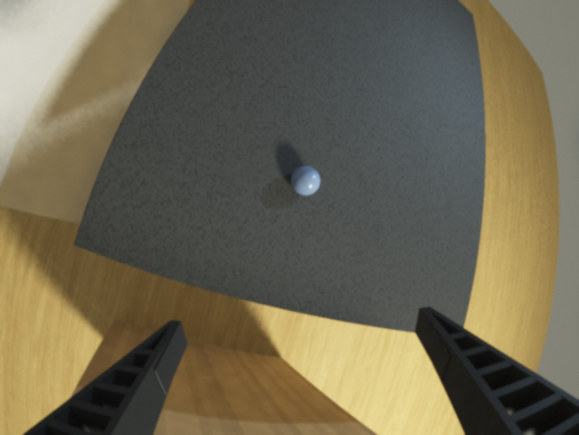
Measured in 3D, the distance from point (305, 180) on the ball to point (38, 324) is 1.27 m.
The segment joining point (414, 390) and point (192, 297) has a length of 1.56 m.
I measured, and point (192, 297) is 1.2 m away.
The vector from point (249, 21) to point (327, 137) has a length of 0.25 m.
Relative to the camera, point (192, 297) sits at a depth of 1.2 m.
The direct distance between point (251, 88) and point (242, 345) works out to 1.17 m.
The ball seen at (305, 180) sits 0.4 m from the camera.
